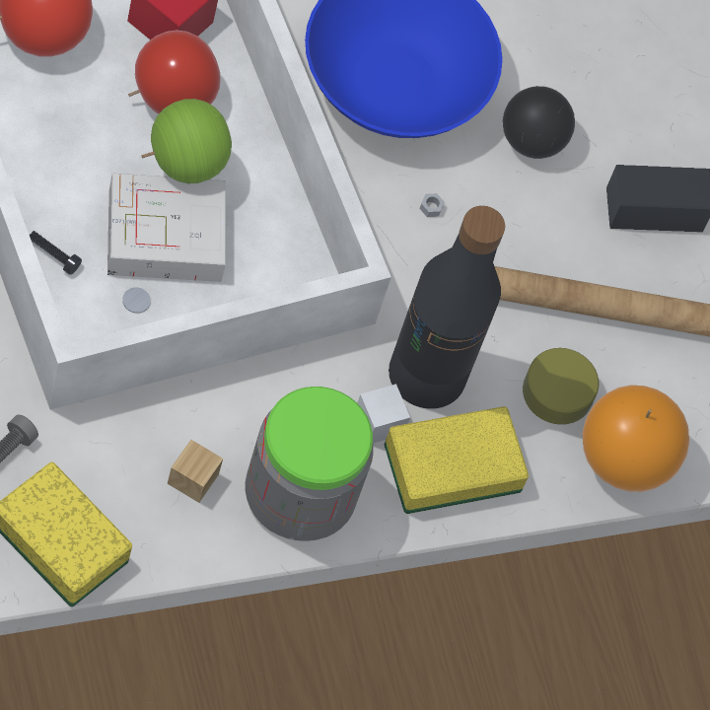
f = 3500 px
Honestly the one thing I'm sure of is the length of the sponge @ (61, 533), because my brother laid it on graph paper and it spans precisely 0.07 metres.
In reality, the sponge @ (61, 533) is 0.05 metres wide.
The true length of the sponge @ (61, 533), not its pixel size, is 0.07 metres.
